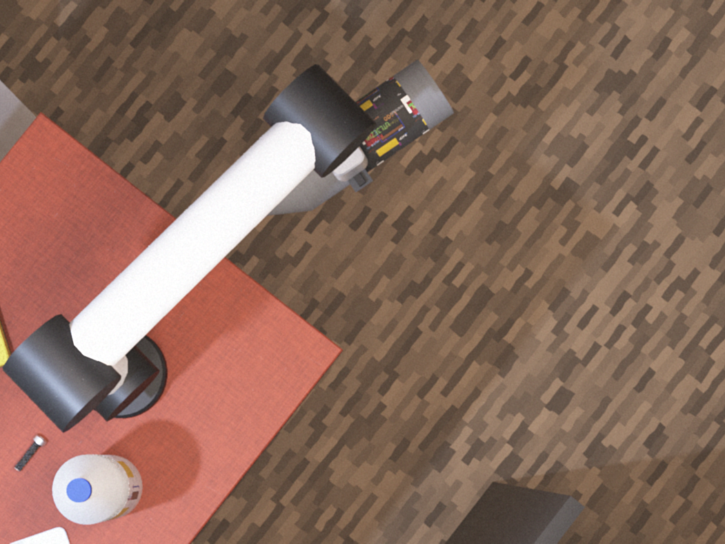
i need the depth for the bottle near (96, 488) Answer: Approx. 2.55 m.
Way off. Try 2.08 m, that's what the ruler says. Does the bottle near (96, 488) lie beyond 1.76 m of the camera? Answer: Yes.
